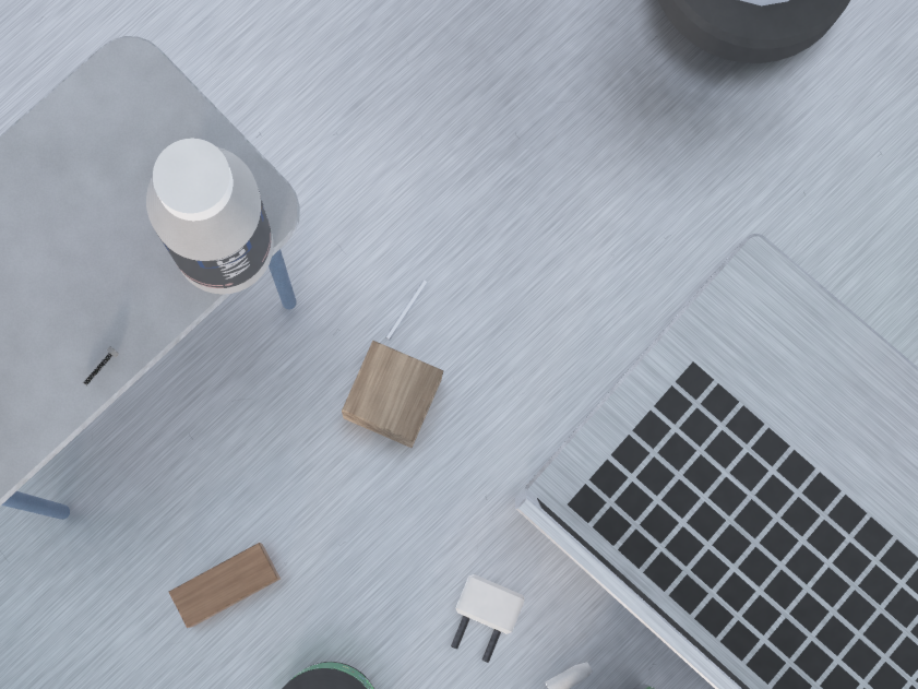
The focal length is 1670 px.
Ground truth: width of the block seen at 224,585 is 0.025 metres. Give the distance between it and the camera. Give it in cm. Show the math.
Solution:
True size ≈ 2.5 cm (given)
Edge pixels: (214, 567), (234, 604)
Size in the image = √((234 - 214)² + (604 - 567)²) = 42 px
Distance = focal length × true size / size in the image = 1670 × 2.5 / 42 = 99.4 cm
